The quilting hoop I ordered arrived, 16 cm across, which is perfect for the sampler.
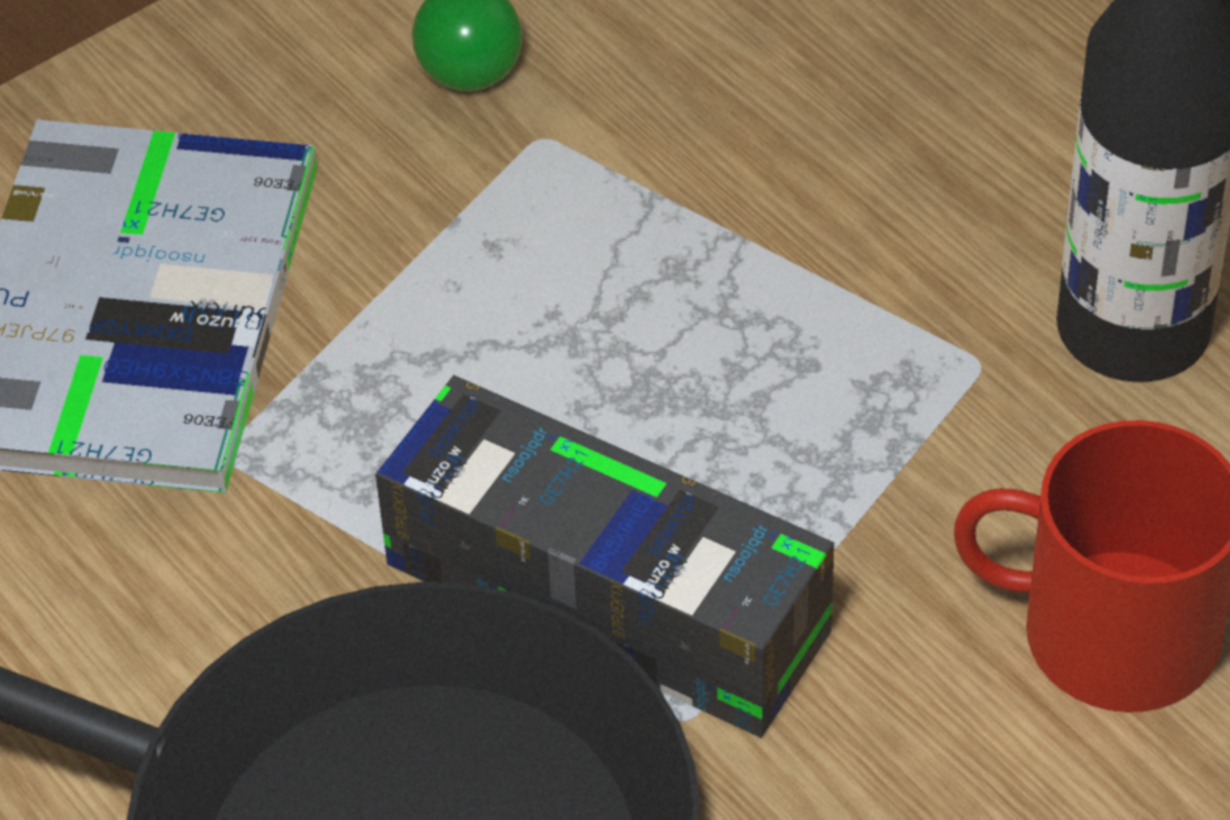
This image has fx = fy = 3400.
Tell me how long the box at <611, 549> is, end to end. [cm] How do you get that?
Depth ≈ 151.3 cm
Endpoints: (392, 452), (818, 650)
Size in pixels = √((818 − 392)² + (650 − 452)²) = 470 px
Real size = depth × size in pixels ÷ focal length = 151.3 × 470 ÷ 3400 = 20.9 cm
